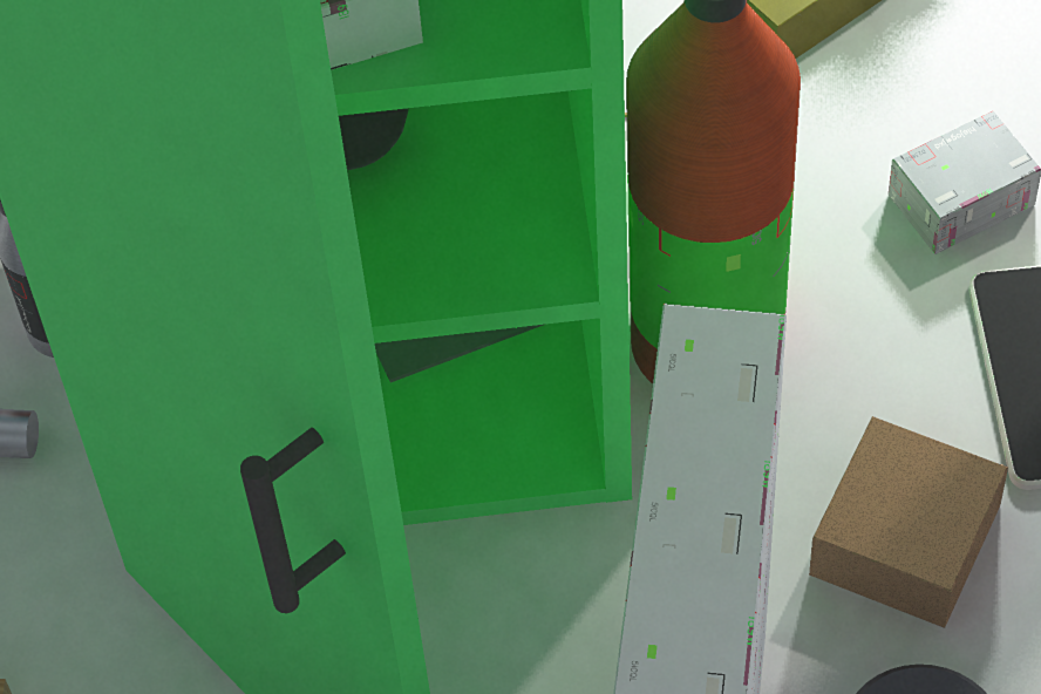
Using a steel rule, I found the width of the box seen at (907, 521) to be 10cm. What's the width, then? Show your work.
True size ≈ 10.0 cm (given)
So the width is 10.0 cm.
